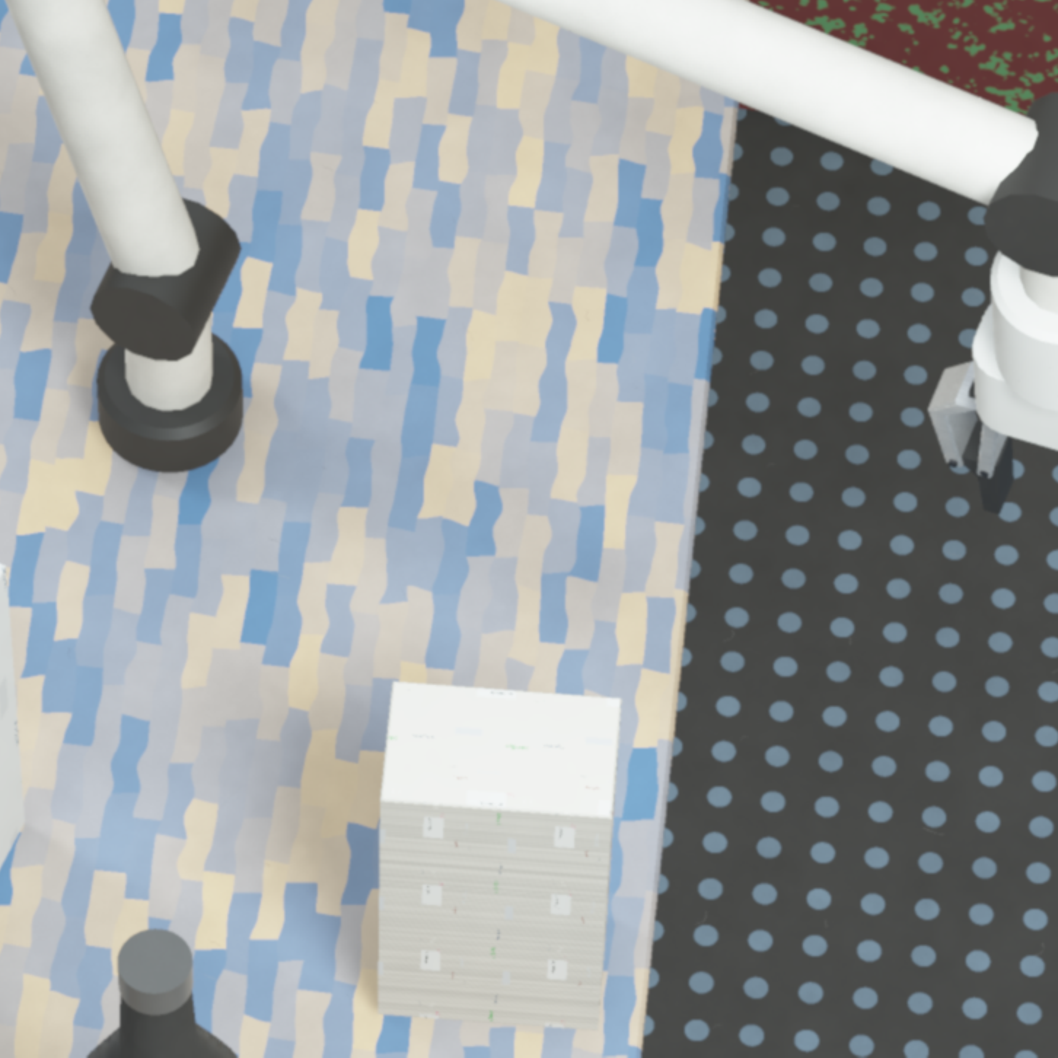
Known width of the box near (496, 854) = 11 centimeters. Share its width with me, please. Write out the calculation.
Physical span = 11.0 cm, as given
So the width is 11.0 cm.
